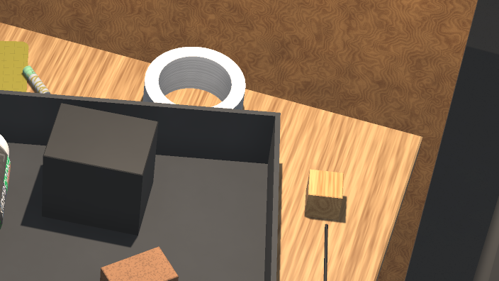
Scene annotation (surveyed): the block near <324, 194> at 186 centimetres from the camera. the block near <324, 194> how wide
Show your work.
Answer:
Depth = 186.0 cm (given)
Endpoints: (305, 192), (342, 196)
Apparent size = sqrt((342 - 305)^2 + (196 - 192)^2) = 37 px
Focal length ≈ 1870 px
Real size = depth * apparent size / focal length = 186.0 * 37 / 1870 = 3.7 cm
